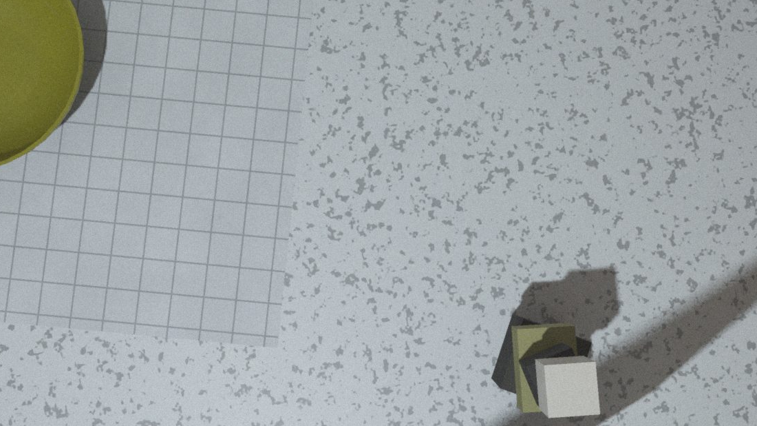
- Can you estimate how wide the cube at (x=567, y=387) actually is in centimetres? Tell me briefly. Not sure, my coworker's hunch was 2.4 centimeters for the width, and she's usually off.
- Just about 3.9 cm.
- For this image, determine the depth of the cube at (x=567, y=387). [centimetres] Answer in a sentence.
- It's about 56.5 cm away.
